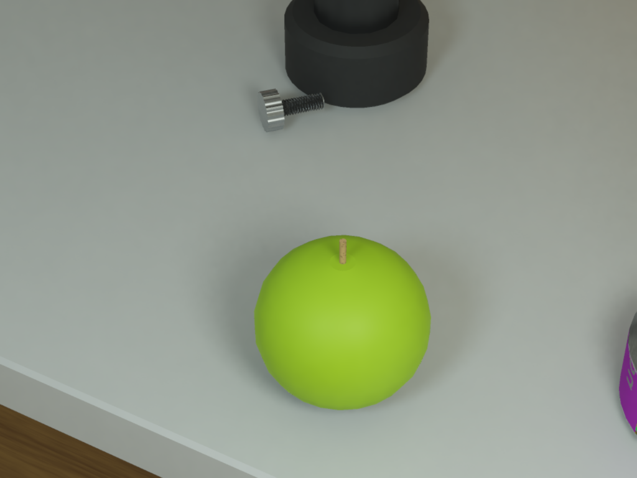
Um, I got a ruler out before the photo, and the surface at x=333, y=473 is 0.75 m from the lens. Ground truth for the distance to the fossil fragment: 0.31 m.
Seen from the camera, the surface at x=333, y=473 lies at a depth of 0.75 m.
